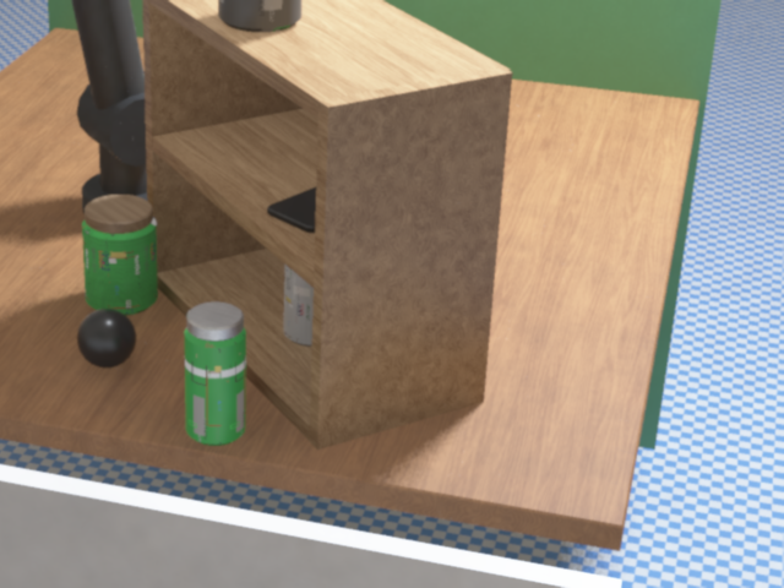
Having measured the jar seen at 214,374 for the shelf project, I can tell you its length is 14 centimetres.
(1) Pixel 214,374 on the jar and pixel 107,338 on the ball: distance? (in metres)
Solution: 0.18
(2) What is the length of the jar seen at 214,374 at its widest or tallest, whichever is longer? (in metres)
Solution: 0.14
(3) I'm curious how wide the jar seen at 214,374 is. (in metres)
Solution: 0.06
